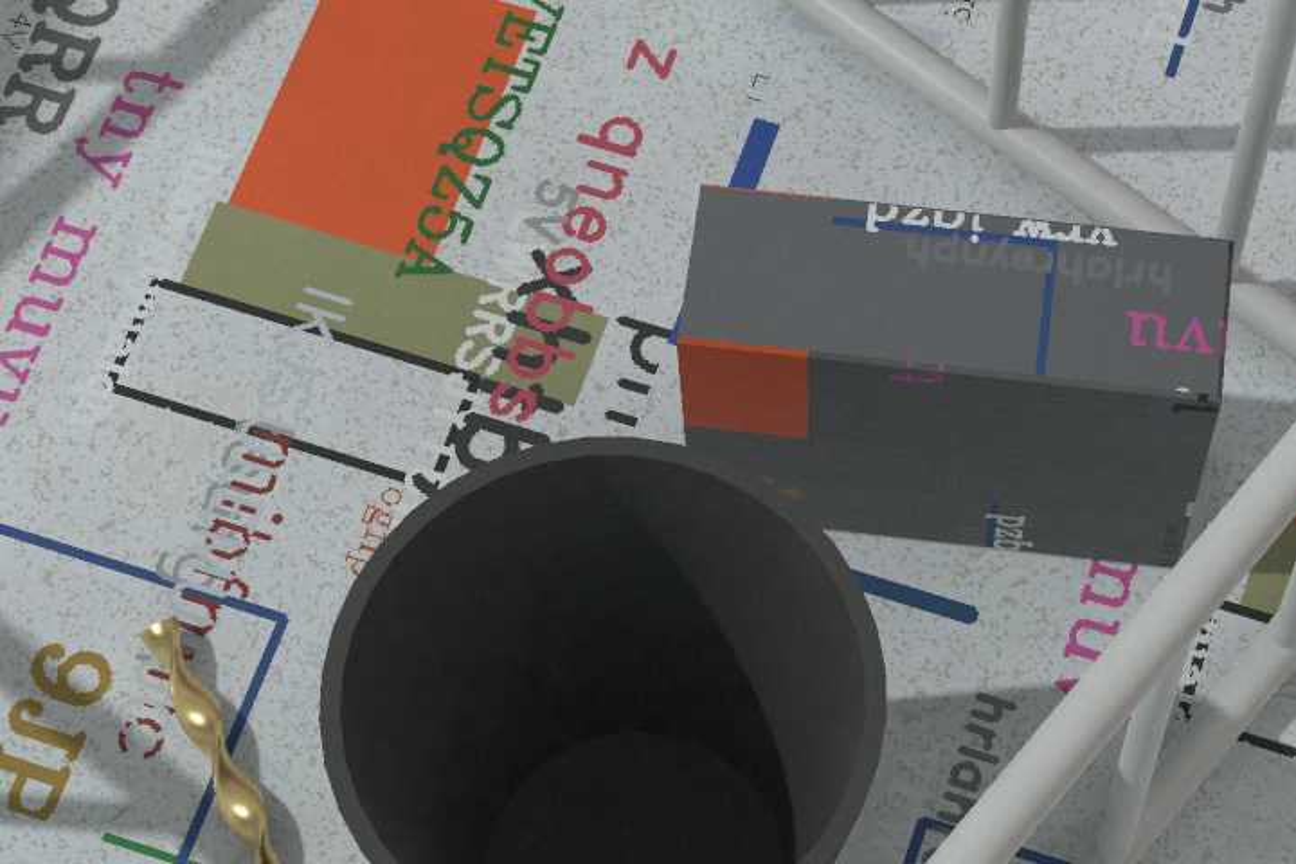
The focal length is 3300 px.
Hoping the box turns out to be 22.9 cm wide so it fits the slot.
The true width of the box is 8.5 cm.
